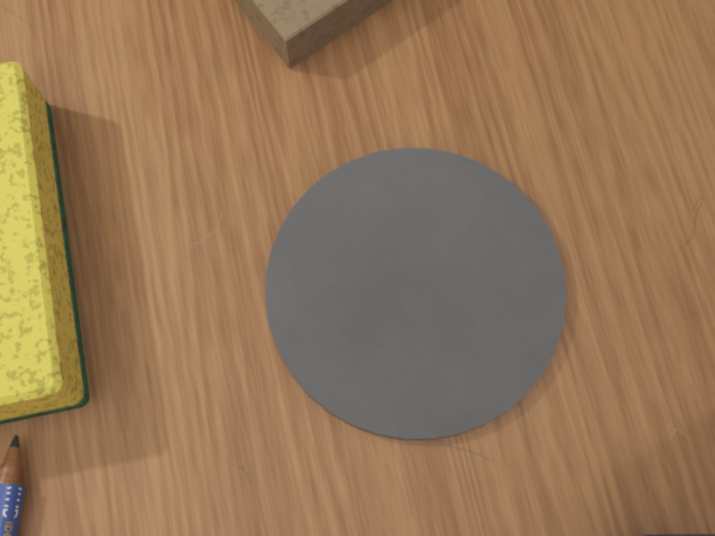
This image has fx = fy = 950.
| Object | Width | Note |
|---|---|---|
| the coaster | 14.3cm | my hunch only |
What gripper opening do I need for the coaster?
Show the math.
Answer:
Depth ≈ 31.8 cm
Opposite edges: (265, 294), (565, 294)
Apparent span = 565 − 265 = 300 px
Real span = depth × apparent span ÷ focal length = 31.8 × 300 ÷ 950 = 10.0 cm
